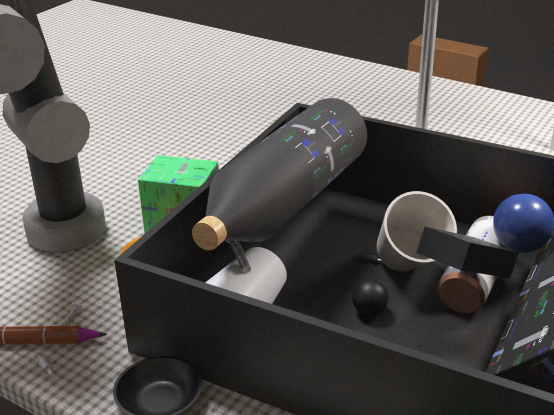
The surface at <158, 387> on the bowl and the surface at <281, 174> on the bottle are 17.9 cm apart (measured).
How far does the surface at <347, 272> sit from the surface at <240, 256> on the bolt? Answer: Approx. 12 cm
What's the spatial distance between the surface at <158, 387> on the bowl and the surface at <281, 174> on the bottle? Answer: 17.9 cm
